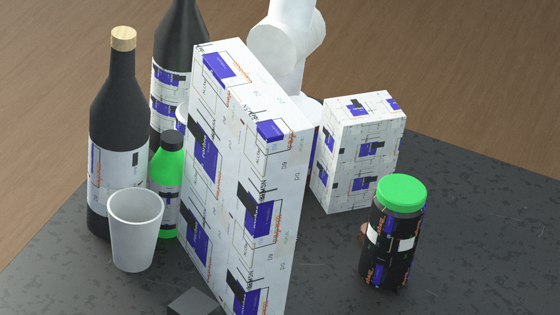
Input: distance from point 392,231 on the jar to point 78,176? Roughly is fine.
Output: 1.3 meters.
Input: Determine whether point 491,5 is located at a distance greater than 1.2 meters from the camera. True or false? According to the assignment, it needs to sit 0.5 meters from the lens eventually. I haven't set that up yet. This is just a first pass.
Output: True.
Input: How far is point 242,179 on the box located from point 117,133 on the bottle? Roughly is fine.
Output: 0.2 meters.
